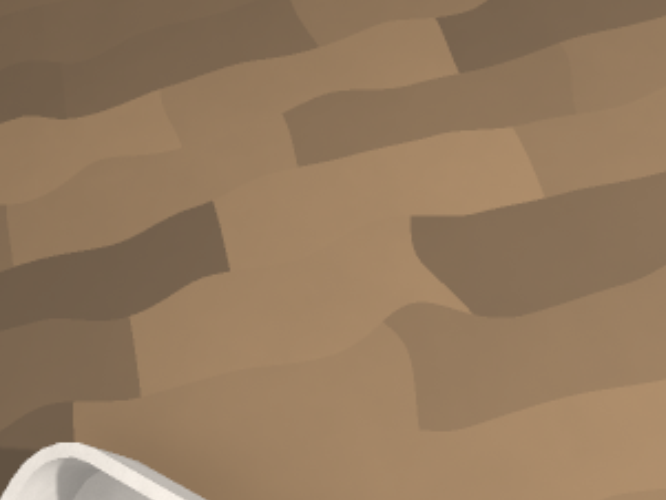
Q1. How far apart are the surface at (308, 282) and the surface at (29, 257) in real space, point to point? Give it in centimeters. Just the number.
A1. 18.2

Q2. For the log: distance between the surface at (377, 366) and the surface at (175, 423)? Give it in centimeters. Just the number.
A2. 11.5

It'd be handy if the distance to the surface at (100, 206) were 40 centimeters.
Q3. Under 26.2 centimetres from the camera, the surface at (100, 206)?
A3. no

